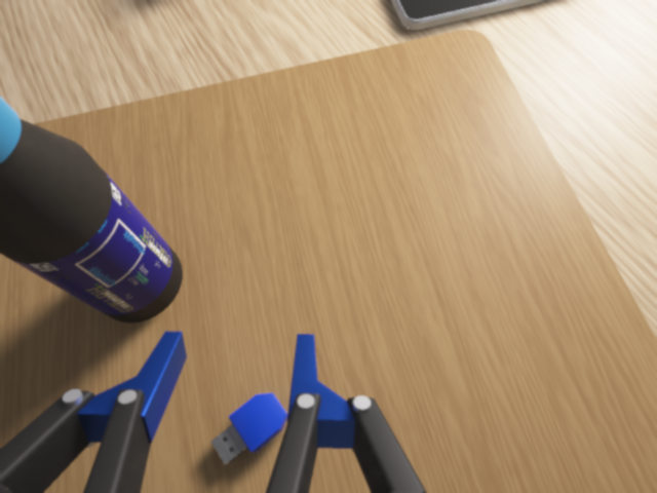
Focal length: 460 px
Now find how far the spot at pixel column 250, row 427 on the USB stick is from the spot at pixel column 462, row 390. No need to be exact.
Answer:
About 10 centimeters.
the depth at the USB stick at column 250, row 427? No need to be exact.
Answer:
About 20 centimeters.
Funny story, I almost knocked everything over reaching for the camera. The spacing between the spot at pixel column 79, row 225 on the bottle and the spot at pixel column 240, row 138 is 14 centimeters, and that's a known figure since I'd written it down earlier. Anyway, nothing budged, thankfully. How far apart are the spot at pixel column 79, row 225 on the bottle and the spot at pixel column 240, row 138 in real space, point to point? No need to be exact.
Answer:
14 centimeters.
